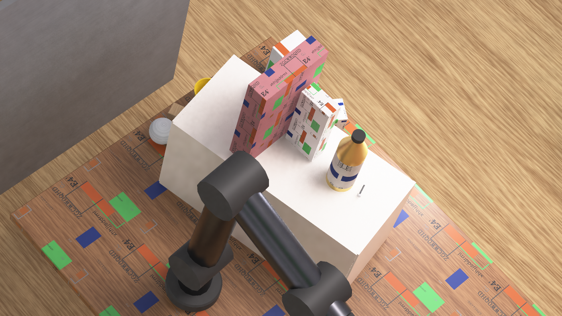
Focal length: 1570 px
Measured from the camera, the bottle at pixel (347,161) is 3.47 m away.
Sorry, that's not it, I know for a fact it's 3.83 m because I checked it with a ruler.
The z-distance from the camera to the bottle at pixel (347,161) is 3.83 m.
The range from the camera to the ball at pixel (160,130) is 4.25 m.
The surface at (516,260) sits 5.11 m from the camera.
